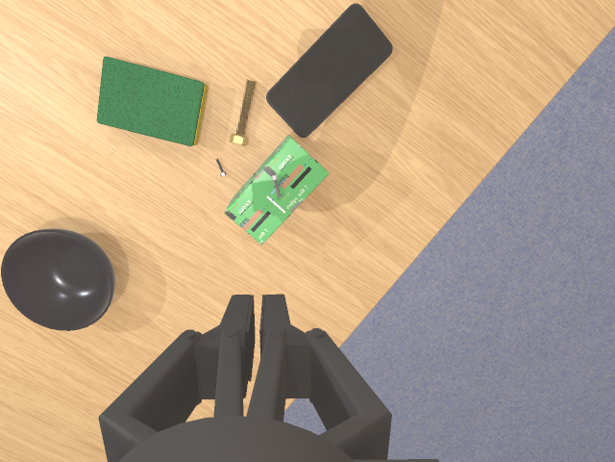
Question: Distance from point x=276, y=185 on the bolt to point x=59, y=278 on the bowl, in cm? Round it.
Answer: My estimate is 33 cm.

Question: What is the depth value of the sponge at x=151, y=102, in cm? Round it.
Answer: 38 cm, roughly.

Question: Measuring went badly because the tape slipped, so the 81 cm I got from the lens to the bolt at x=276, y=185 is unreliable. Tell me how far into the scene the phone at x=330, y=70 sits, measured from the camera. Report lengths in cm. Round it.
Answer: 41 cm from the camera.

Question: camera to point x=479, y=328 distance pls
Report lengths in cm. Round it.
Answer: 154 cm from the camera.

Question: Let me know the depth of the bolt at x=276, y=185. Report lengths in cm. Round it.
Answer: Close to 36 cm.

